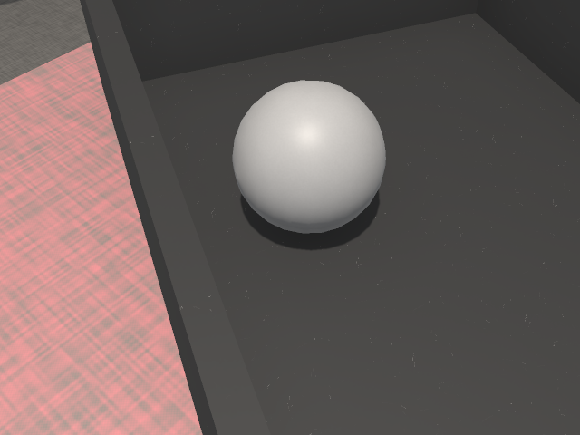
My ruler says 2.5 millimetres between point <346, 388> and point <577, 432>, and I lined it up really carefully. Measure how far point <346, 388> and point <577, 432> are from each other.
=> About 83 millimetres, going by the photo. Is 2.5 millimetres a typo?
